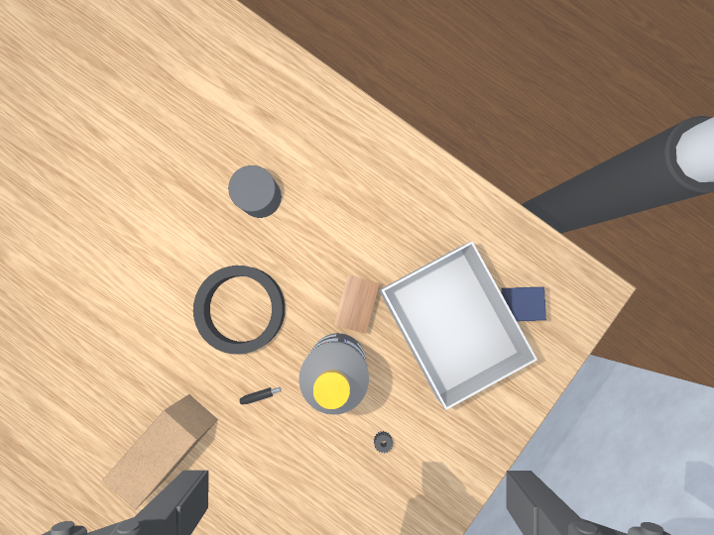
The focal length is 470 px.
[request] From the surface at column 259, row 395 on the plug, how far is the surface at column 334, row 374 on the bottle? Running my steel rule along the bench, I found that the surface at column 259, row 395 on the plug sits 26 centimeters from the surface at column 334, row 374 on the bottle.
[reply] A string stretched from the surface at column 259, row 395 on the plug to the surface at column 334, row 374 on the bottle would measure 26 centimeters.
